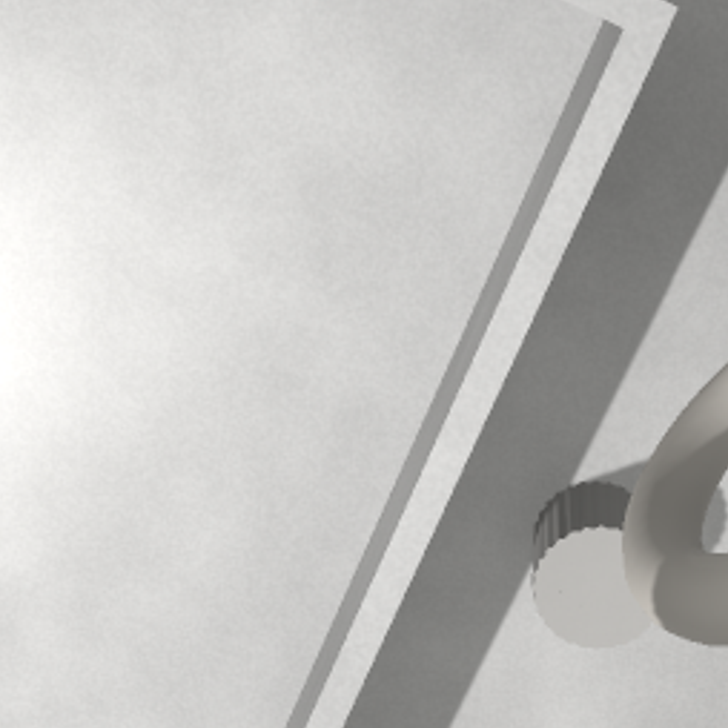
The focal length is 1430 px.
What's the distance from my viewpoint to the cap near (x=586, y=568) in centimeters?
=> 20.9 centimetres
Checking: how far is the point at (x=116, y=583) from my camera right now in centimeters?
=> 23.8 centimetres
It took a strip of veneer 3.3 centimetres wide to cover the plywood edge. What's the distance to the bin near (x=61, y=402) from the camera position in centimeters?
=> 23.1 centimetres
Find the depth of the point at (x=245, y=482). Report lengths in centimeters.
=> 23.1 centimetres
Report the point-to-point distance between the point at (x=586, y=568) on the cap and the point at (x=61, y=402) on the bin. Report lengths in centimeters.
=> 8.6 centimetres
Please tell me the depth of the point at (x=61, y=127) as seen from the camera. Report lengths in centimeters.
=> 22 centimetres
